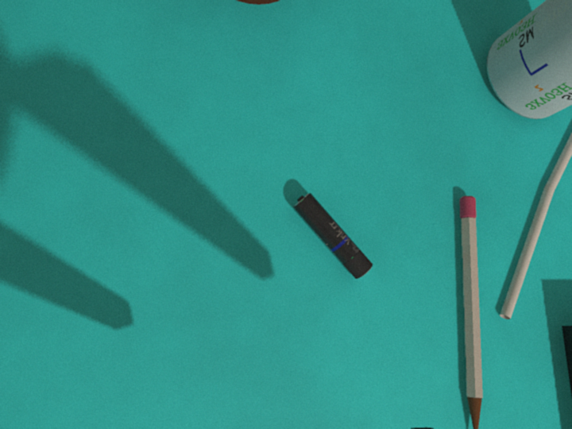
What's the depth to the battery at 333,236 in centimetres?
The camera is 22.8 centimeters from the battery at 333,236.

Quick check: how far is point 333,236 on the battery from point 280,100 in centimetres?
Looks like 7.1 centimeters.

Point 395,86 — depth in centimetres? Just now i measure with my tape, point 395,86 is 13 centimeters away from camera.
The answer is 13 centimeters.

